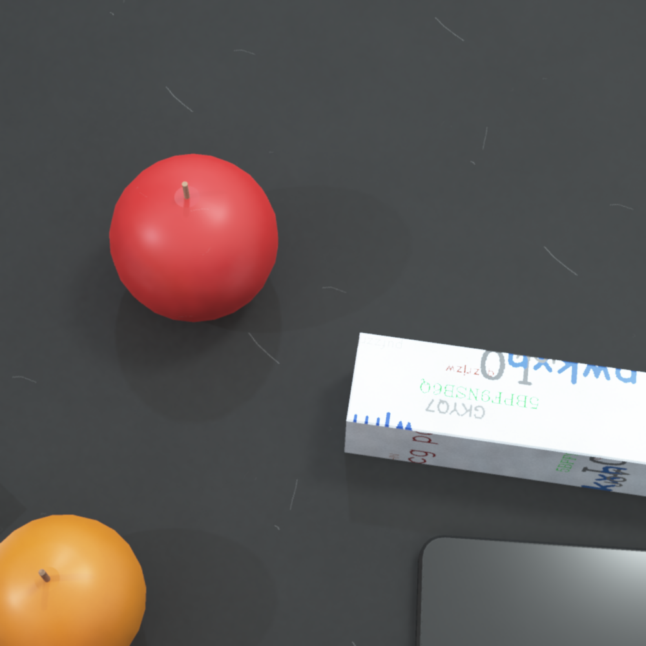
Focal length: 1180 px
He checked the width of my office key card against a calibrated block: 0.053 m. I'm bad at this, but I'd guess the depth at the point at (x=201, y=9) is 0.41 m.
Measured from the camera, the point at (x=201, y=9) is 0.65 m away.
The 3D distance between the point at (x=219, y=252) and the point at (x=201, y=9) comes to 0.2 m.
